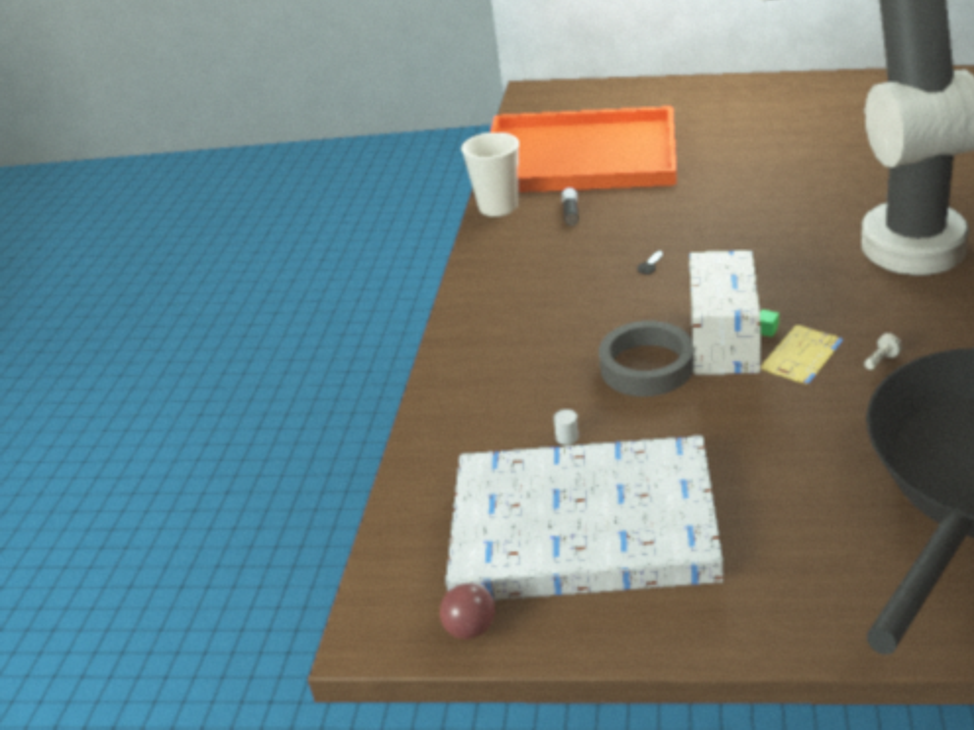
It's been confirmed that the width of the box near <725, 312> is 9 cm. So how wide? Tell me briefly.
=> 9 cm
